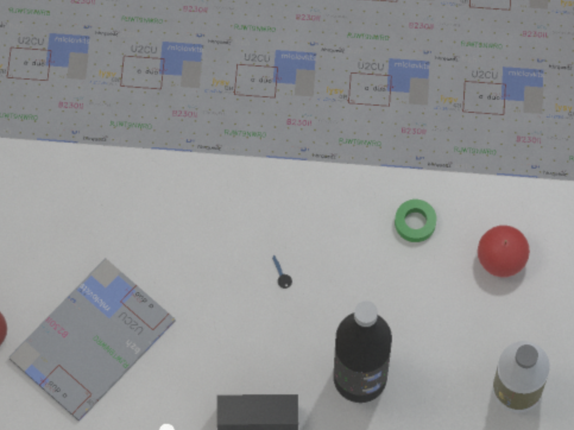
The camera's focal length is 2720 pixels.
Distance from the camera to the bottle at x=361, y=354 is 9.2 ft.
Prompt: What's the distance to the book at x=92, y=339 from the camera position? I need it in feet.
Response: 9.7

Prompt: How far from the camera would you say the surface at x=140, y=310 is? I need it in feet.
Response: 9.8

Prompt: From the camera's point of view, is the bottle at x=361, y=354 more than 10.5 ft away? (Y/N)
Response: N.

